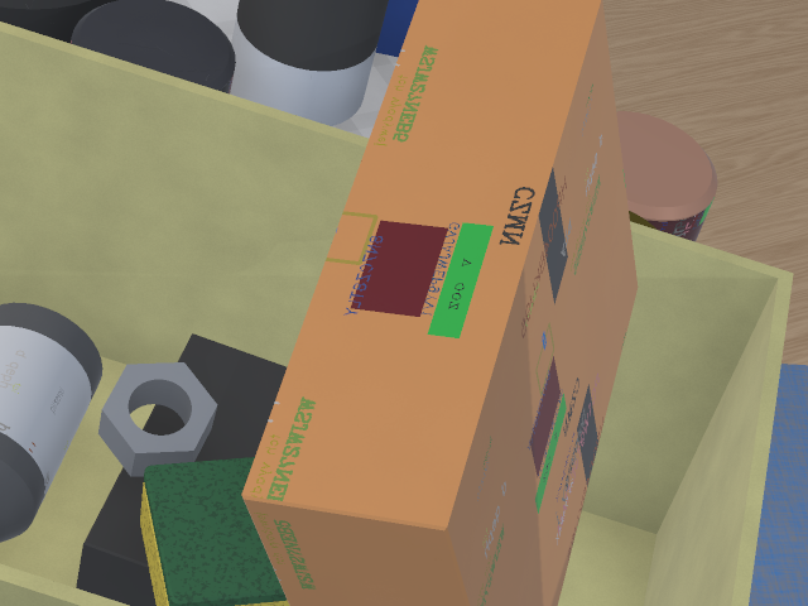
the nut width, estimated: 4.2 cm.
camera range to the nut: 80.5 cm.
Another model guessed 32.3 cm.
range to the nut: 80.5 cm.
